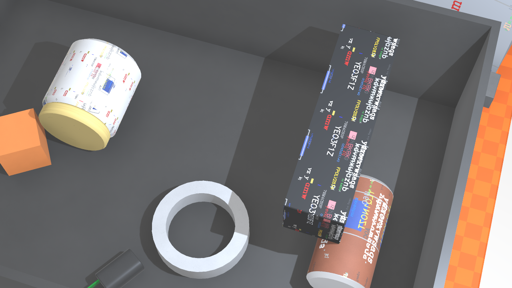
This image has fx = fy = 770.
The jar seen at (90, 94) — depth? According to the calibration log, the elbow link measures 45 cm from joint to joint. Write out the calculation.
Real span ≈ 12.8 cm
Endpoints: (66, 142), (114, 45)
Span in the image = √((114 - 66)² + (142 - 45)²) = 108 px
Depth = focal length · real span / span in the image = 770 · 12.8 / 108 = 91.3 cm
